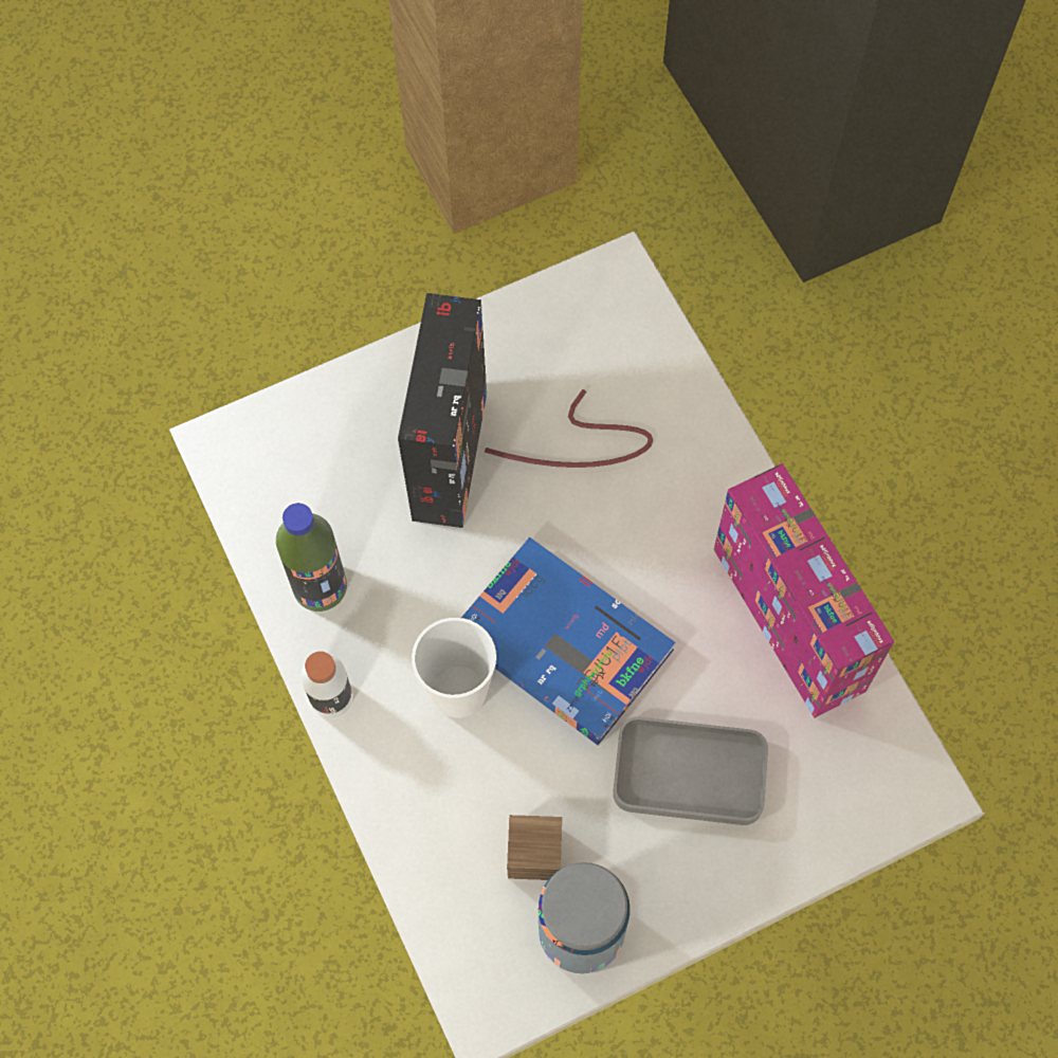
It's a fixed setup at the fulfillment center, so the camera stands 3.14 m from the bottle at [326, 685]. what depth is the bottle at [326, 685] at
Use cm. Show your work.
Distance = 314.0 cm (as stated)
No estimate is needed, so the answer is 314.0 cm.
